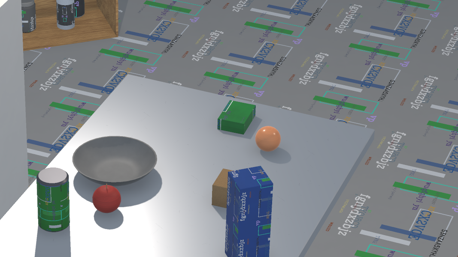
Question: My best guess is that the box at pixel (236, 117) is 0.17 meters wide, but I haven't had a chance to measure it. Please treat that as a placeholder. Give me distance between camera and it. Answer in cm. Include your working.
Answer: True span ≈ 7.2 cm
Endpoints: (220, 114), (252, 120)
Span in pixels = √((252 − 220)² + (120 − 114)²) = 33 px
Focal length ≈ 1700 px
Depth = focal length × true span ÷ span in pixels = 1700 × 7.2 ÷ 33 = 370.9 cm
